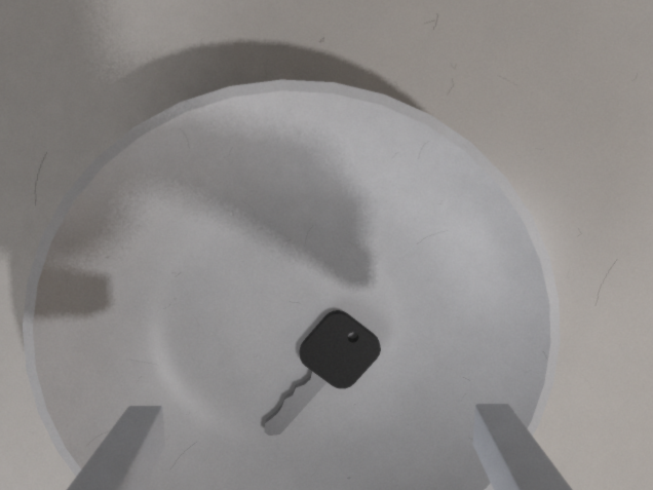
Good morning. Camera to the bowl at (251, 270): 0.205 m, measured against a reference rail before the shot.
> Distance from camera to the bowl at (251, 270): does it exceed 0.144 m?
yes
